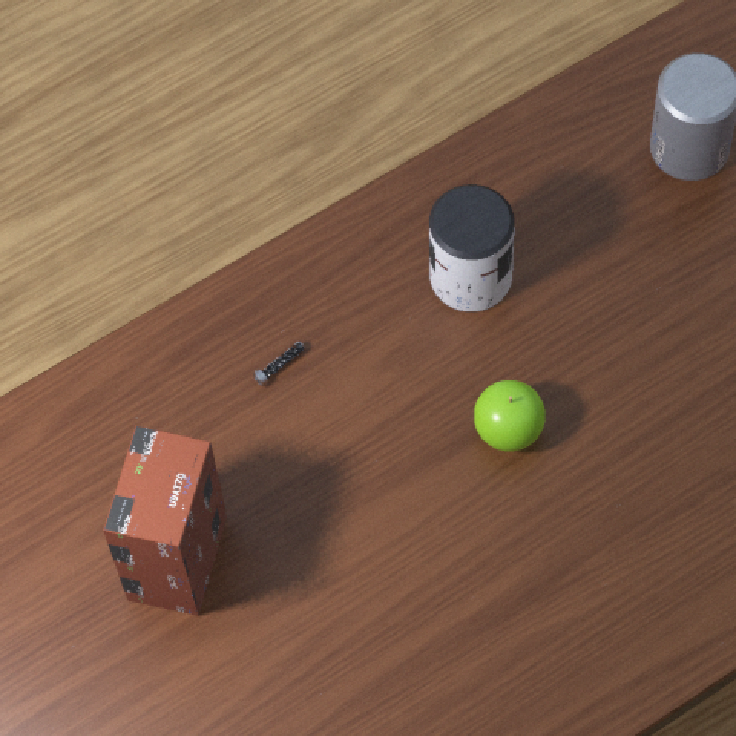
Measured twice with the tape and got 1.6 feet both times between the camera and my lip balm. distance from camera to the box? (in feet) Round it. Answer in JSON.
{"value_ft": 7}

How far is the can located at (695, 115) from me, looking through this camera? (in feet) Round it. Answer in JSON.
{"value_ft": 7}

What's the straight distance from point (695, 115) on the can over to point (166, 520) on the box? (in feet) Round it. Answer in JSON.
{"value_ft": 2}

